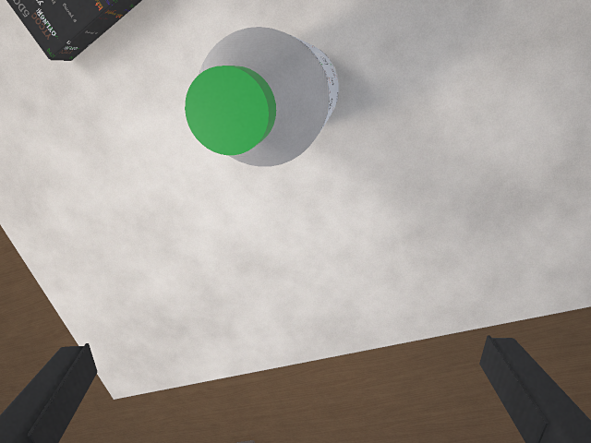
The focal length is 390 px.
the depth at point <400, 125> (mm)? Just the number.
278
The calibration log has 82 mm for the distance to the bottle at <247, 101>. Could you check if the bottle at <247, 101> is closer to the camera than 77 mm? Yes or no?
No.
